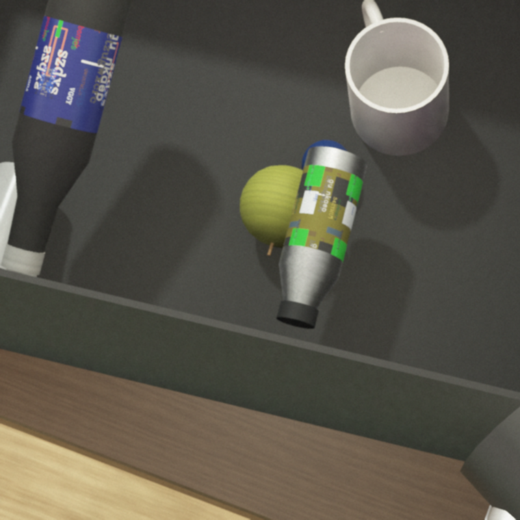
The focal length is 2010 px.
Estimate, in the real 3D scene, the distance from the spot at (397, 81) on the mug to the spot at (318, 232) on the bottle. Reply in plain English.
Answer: Straight-line distance, the spot at (397, 81) on the mug to the spot at (318, 232) on the bottle: 0.2 metres.
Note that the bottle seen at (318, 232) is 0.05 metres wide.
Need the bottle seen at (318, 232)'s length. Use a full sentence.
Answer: The overall length of the bottle seen at (318, 232) works out to 0.15 metres.
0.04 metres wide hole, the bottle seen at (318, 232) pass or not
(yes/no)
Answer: no
